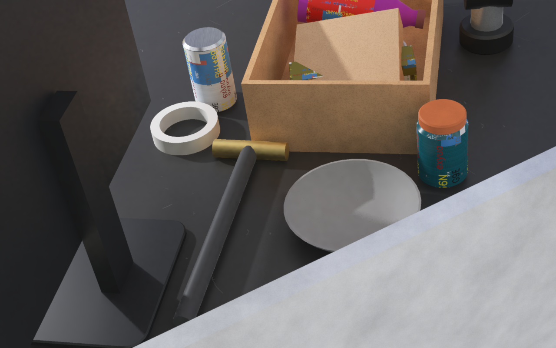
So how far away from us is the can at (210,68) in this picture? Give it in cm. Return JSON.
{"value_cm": 133.2}
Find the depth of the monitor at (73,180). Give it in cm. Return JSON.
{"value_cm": 98.4}
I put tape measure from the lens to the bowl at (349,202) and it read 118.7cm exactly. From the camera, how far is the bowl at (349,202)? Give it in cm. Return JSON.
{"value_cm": 118.7}
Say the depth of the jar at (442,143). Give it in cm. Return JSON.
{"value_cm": 113.5}
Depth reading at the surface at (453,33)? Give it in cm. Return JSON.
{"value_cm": 148.2}
